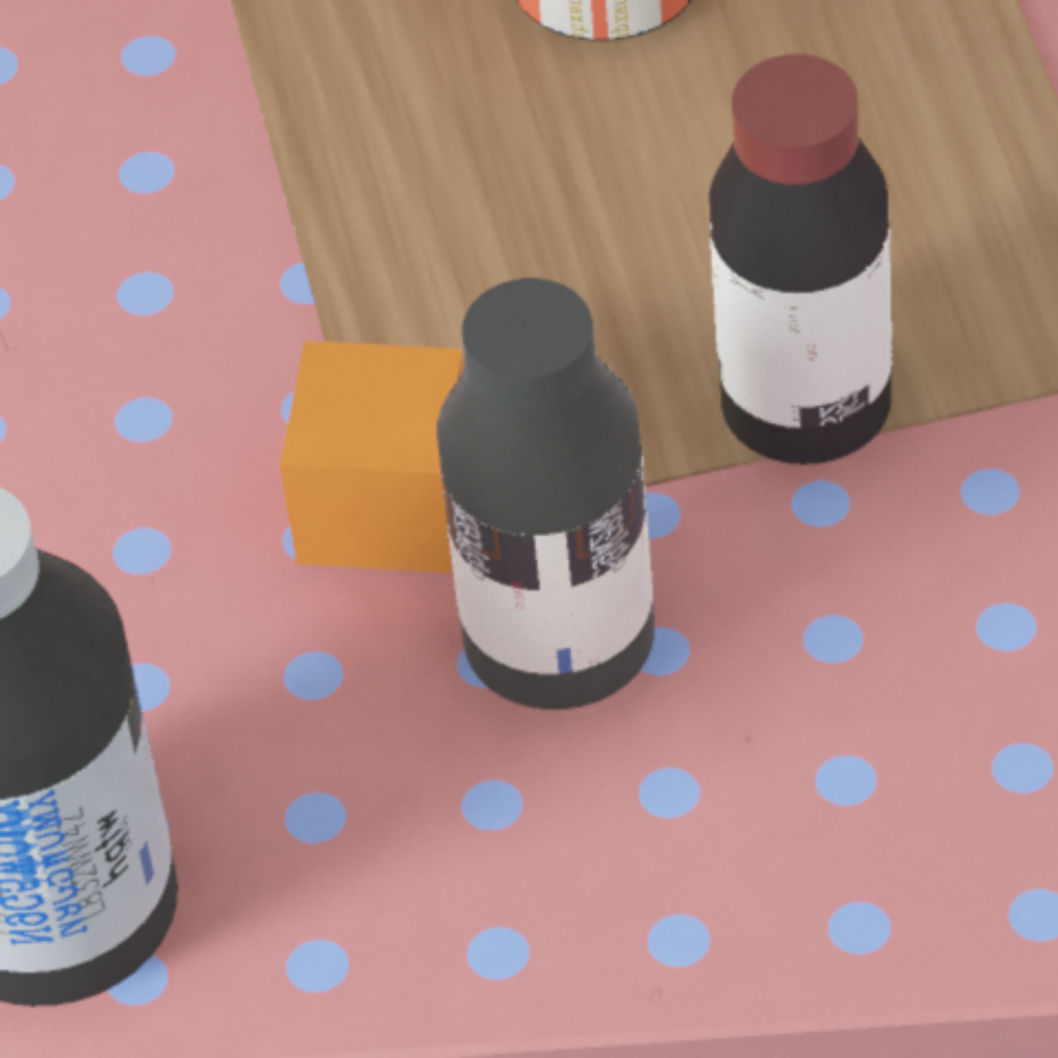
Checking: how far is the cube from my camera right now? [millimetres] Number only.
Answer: 1256
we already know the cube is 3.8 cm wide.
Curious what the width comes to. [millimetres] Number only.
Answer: 38
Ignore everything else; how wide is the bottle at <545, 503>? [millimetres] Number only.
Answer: 46
